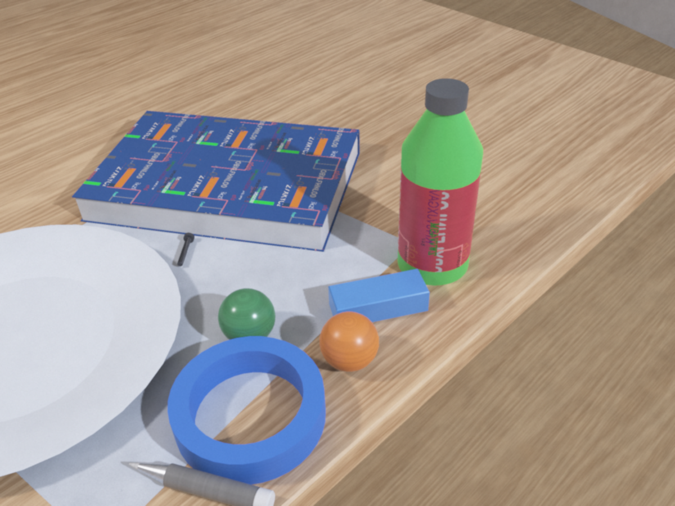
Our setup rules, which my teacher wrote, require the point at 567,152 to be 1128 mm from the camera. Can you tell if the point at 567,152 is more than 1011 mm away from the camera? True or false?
False
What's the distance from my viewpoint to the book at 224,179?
625 mm
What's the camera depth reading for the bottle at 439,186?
486 mm
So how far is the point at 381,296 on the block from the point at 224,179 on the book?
206 mm
